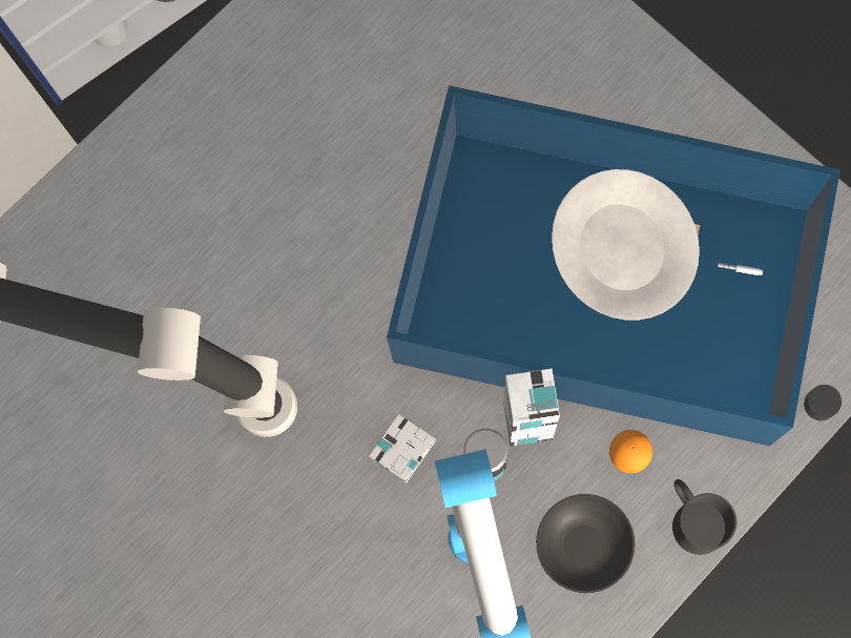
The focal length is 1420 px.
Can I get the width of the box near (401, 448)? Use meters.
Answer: 0.07 m
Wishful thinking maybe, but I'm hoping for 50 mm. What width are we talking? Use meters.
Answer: 0.07 m
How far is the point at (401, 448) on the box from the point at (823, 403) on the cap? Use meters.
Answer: 0.65 m
